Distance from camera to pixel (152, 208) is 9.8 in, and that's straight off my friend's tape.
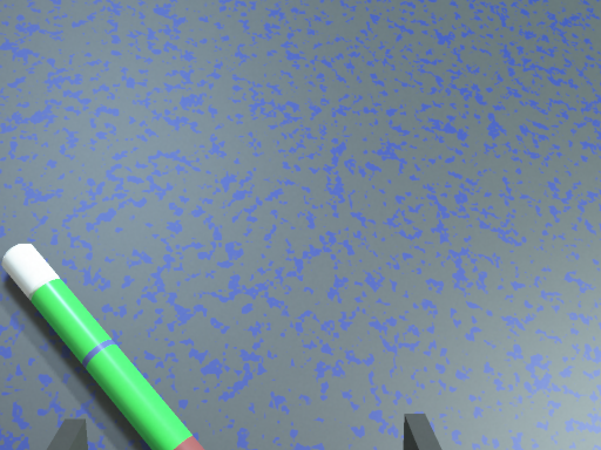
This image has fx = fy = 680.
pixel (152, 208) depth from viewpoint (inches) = 9.8
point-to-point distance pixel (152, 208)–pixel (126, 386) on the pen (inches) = 2.9
